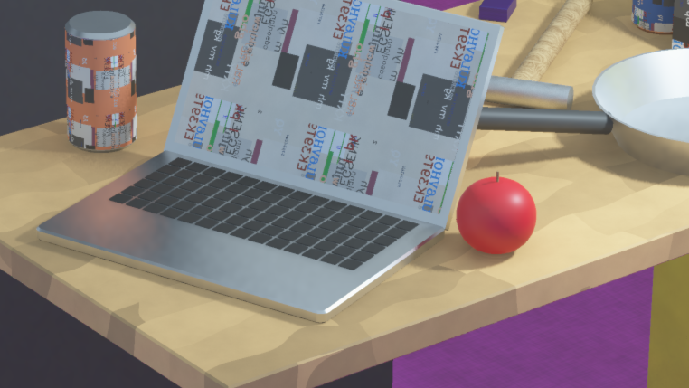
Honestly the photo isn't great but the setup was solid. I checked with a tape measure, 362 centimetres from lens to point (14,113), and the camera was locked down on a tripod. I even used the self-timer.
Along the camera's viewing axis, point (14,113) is 362 centimetres out.
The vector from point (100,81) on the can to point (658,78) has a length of 56 centimetres.
